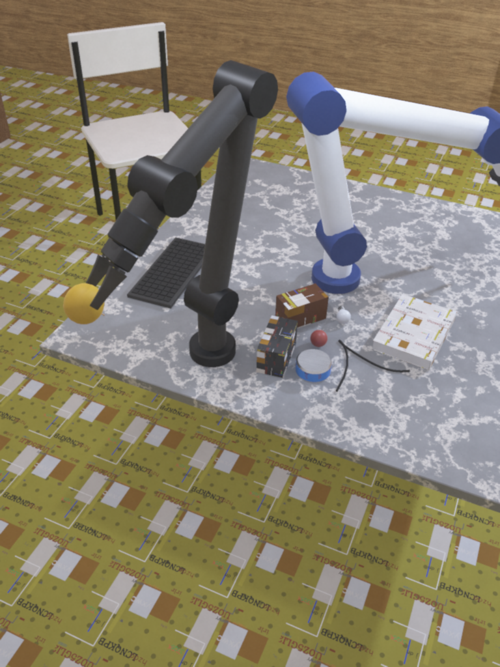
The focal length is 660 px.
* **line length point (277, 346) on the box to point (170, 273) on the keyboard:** 1.5 ft
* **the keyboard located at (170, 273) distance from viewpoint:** 6.1 ft
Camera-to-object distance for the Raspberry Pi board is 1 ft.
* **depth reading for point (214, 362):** 5.2 ft
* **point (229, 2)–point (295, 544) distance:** 10.9 ft
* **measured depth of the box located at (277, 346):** 5 ft
